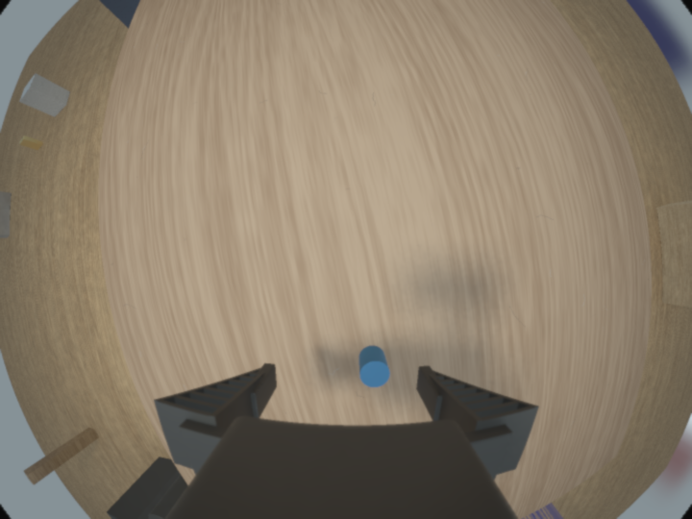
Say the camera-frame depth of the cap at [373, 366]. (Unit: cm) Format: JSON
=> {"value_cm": 15}
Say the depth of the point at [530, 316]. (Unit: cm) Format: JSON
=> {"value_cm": 17.4}
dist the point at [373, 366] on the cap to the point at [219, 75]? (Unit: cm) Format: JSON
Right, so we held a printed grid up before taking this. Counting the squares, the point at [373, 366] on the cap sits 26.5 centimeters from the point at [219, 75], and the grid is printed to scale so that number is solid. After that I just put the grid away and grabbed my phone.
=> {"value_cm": 26.5}
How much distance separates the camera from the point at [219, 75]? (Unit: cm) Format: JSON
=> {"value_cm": 17.6}
